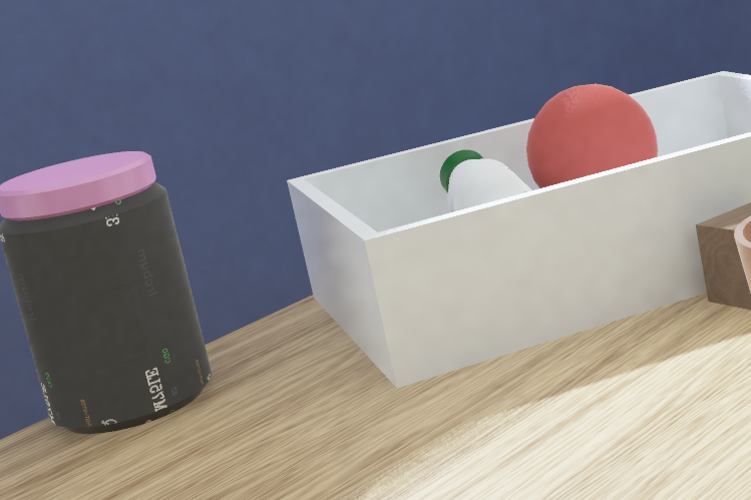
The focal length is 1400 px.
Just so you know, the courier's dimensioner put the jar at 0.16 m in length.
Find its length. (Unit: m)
0.16
